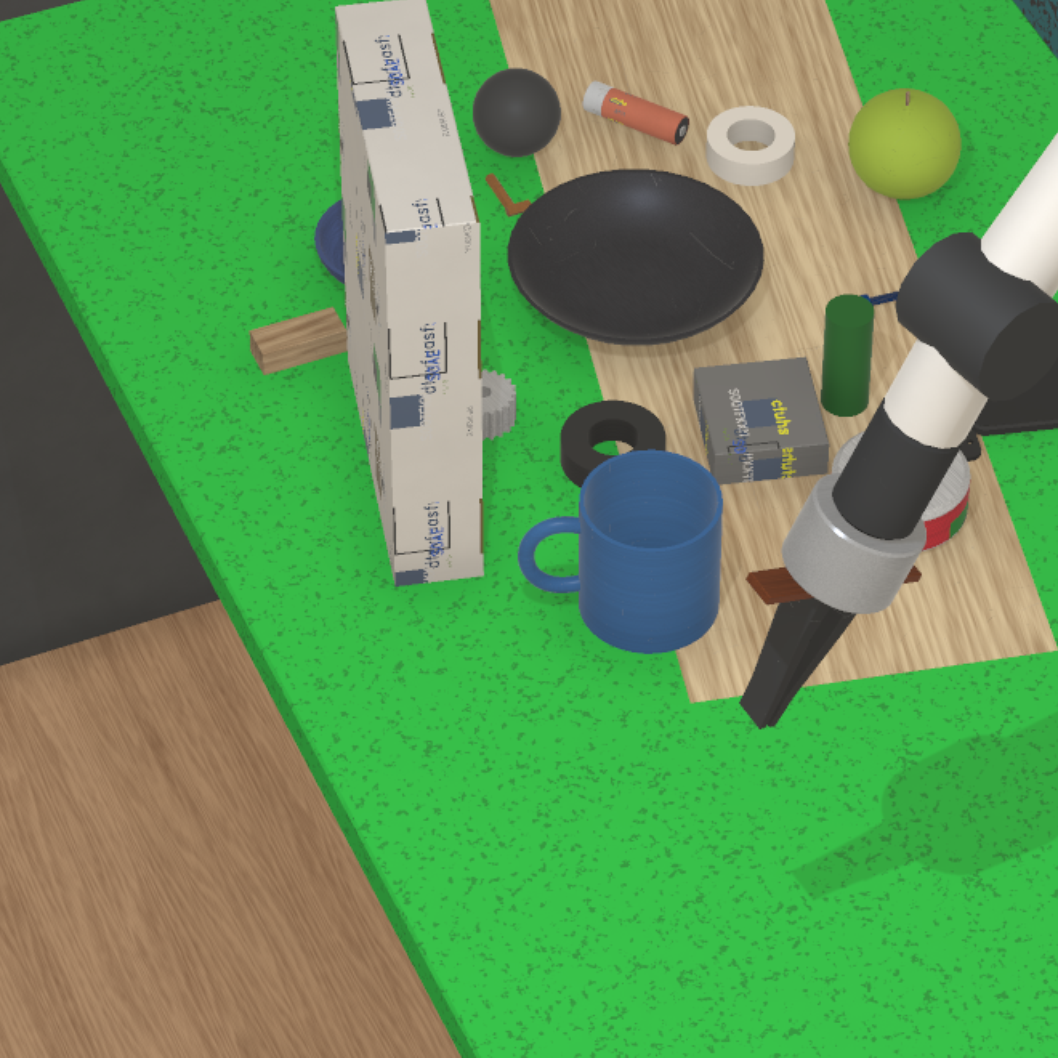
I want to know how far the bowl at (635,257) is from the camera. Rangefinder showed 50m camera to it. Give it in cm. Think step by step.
50m can't be right, so I'll go by the picture.
Actual span ≈ 16.3 cm
Edges: (508, 257), (763, 257)
Span in the image = 763 − 508 = 255 px
Focal length ≈ 5060 px
Distance = focal length × actual span ÷ span in the image = 5060 × 16.3 ÷ 255 = 323.4 cm
